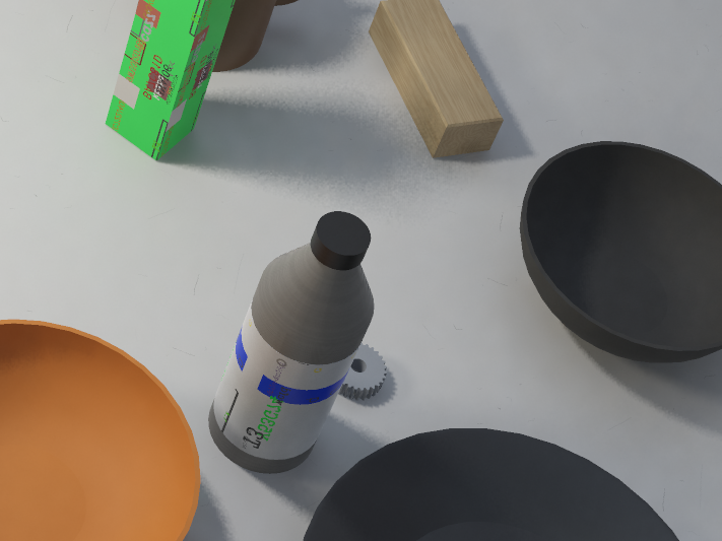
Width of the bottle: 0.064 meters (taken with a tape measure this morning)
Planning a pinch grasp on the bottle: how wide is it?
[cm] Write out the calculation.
Physical size = 6.4 cm (as stated)
So the width is 6.4 cm.
